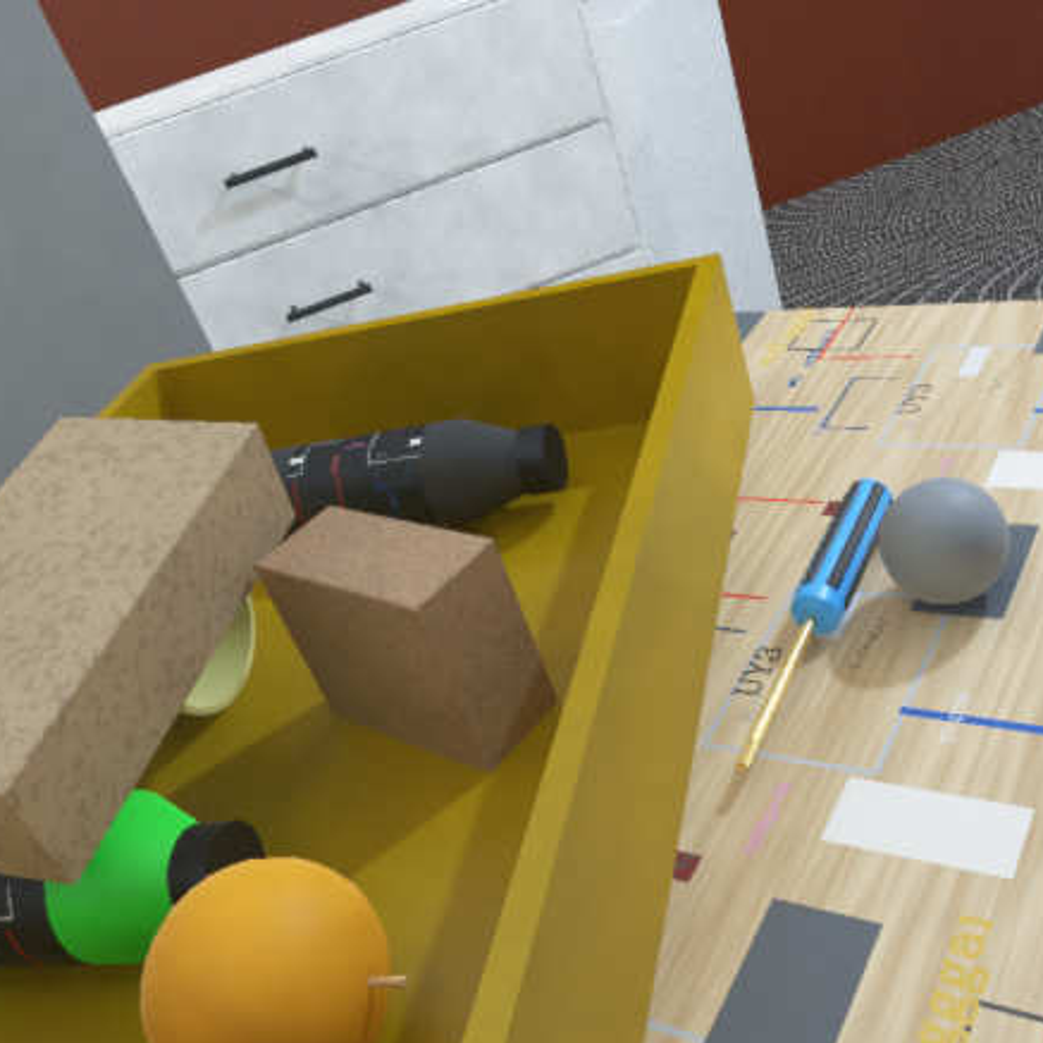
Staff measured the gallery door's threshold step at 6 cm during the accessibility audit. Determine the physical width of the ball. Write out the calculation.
Depth ≈ 39.9 cm
Opposite edges: (879, 540), (1008, 540)
Apparent span = 1008 - 879 = 129 px
Focal length ≈ 1210 px
Actual span = depth × apparent span / focal length = 39.9 × 129 / 1210 = 4.3 cm
